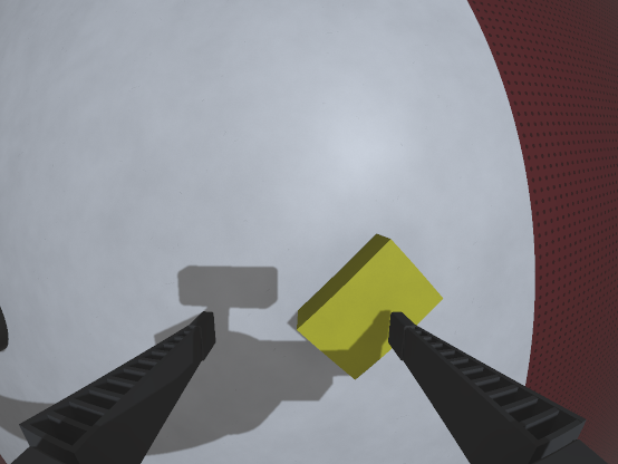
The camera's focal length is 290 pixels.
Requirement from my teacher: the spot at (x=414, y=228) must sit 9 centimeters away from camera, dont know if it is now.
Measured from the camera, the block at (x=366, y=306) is 17 centimeters away.
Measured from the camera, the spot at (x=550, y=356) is 97 centimeters away.
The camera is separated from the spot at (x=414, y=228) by 20 centimeters.
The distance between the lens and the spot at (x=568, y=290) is 94 centimeters.
